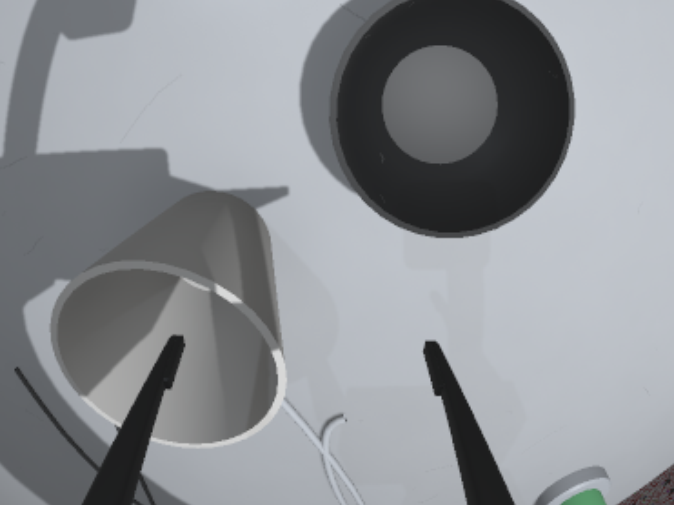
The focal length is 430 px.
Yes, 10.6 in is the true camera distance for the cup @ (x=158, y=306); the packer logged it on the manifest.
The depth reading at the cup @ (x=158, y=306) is 10.6 in.
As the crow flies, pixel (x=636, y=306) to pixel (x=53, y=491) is 29.7 in.
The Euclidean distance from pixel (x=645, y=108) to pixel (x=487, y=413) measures 12.2 in.
